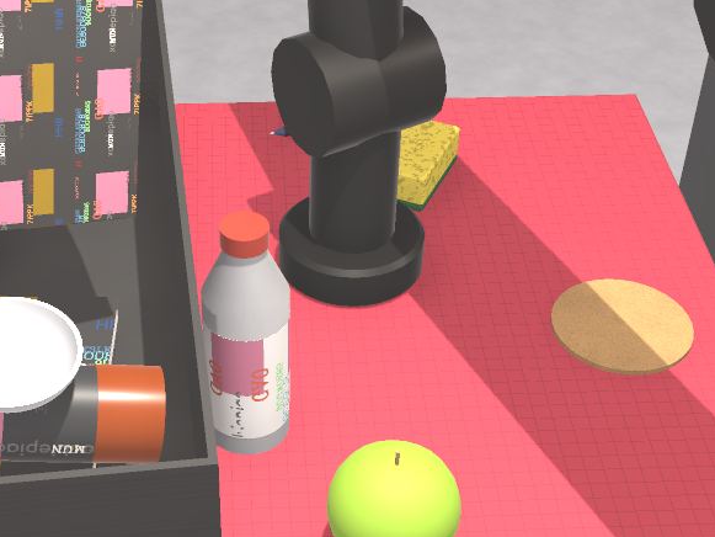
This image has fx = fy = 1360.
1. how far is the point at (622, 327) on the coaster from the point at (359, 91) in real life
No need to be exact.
27cm
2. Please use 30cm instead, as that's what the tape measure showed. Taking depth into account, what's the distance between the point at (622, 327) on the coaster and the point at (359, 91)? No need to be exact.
30cm
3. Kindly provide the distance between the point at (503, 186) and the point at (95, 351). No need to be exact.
44cm
